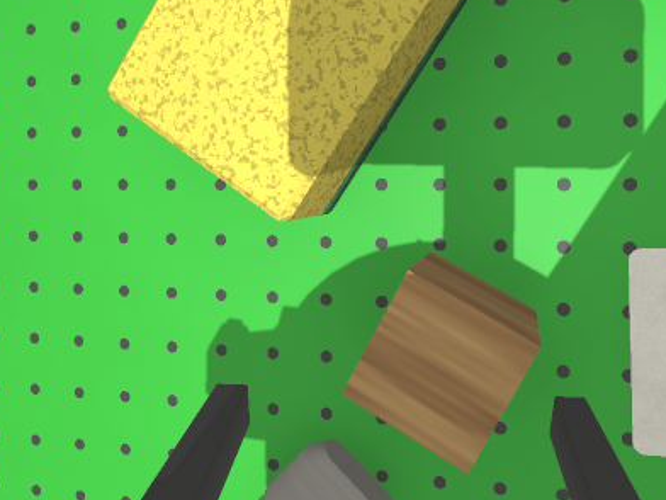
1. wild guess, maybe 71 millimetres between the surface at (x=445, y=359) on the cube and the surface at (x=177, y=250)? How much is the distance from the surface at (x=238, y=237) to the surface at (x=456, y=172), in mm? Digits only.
69
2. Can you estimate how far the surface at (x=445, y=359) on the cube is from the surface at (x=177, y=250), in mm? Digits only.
95
